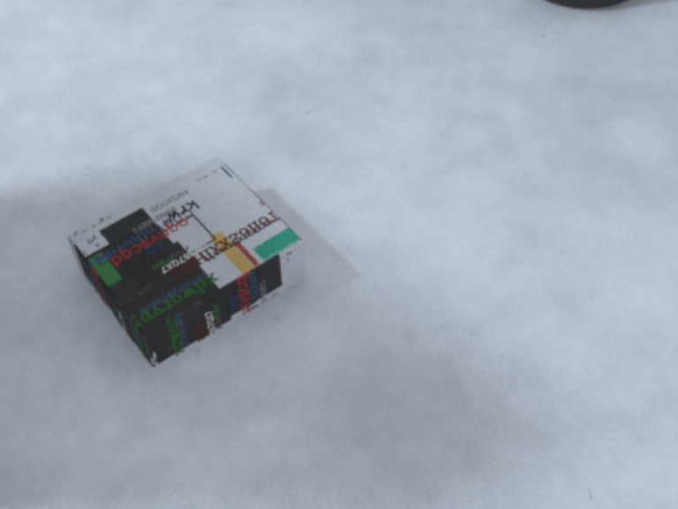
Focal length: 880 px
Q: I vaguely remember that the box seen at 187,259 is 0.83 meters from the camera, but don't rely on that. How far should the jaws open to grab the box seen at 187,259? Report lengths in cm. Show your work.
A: Distance from the camera: about 40.9 cm
Edges: (105, 306), (267, 206)
Size in pixels = sqrt((267 - 105)^2 + (306 - 206)^2) = 190 px
Physical size = distance from the camera * size in pixels / focal length = 40.9 * 190 / 880 = 8.8 cm
